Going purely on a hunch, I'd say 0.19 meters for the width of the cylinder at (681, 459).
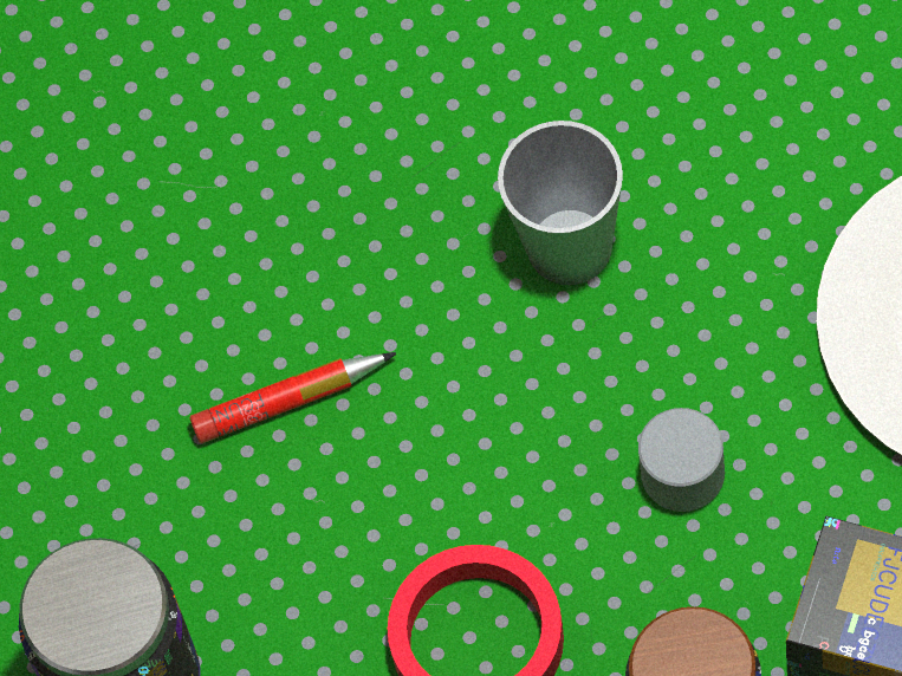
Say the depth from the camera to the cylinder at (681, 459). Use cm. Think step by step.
Real span ≈ 4.7 cm
Edge pixels: (640, 462), (723, 456)
Span in pixels = √((723 − 640)² + (462 − 456)²) = 83 px
Focal length ≈ 4600 px
Depth = focal length × real span / span in pixels = 4600 × 4.7 / 83 = 260.5 cm
